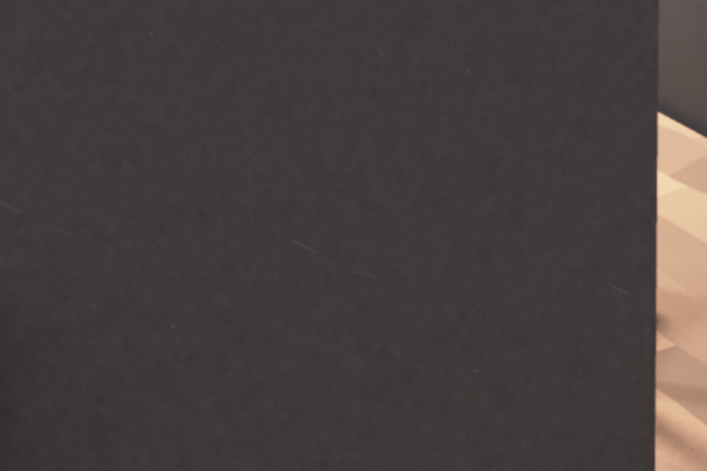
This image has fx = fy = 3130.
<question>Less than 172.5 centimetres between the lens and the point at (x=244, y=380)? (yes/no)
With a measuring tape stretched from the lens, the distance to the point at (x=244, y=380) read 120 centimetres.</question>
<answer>yes</answer>
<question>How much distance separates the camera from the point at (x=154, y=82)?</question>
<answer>115.3 centimetres</answer>
